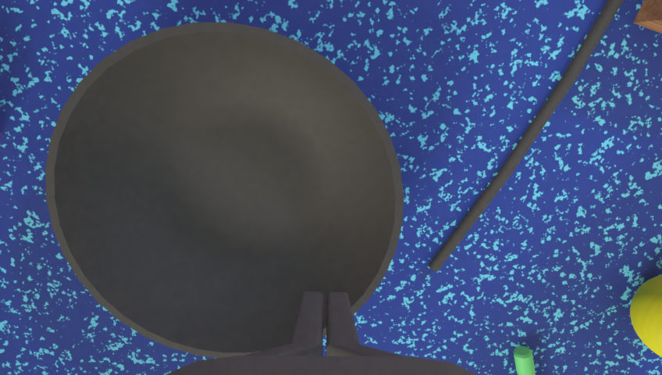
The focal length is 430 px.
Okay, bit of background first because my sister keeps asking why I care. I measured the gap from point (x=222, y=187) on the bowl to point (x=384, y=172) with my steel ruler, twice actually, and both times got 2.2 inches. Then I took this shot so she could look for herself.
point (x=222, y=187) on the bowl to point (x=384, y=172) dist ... 2.2 inches.
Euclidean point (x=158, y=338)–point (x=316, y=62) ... 3.8 inches.
